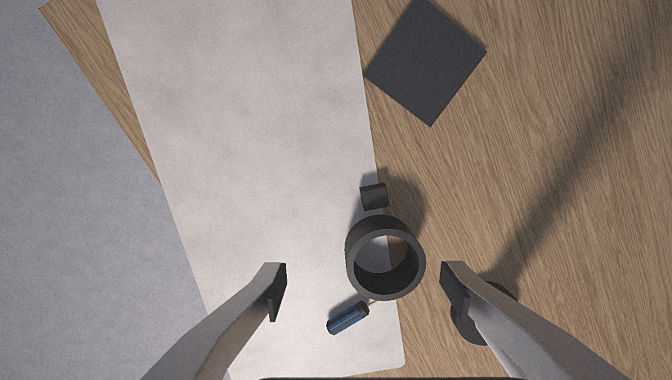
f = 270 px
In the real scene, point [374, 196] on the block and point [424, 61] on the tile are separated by 16.1 centimeters, point to point.
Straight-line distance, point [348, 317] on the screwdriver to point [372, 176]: 19.1 centimeters.
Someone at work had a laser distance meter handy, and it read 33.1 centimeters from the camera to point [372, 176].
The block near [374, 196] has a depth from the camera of 31.8 centimeters.
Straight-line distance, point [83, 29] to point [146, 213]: 102.5 centimeters.
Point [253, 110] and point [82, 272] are 142.6 centimeters apart.
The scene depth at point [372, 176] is 33.1 centimeters.
